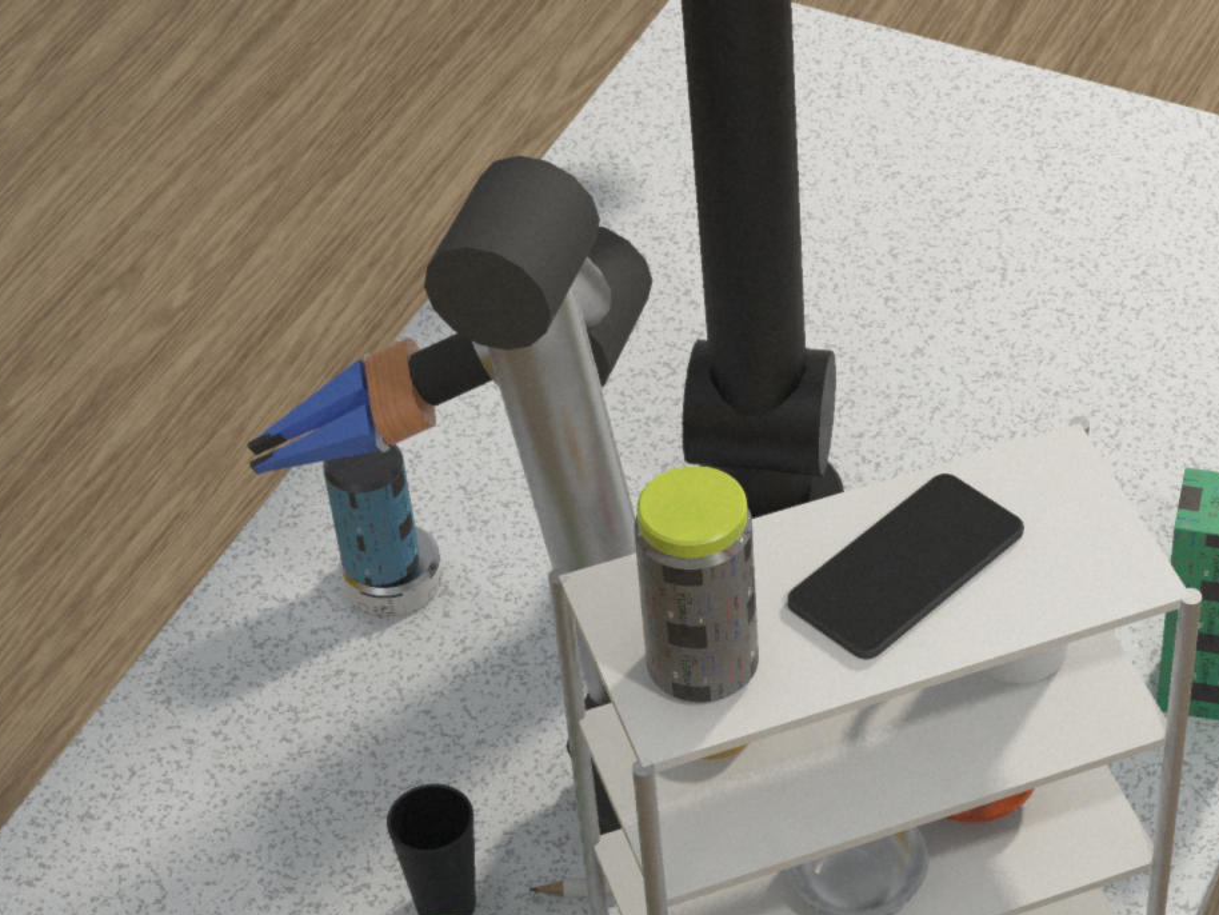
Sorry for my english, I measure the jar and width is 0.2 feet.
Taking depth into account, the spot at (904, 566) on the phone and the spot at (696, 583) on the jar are 0.6 feet apart.
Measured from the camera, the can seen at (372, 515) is 6.9 feet away.
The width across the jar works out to 0.2 feet.
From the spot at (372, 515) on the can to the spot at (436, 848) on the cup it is 1 foot.
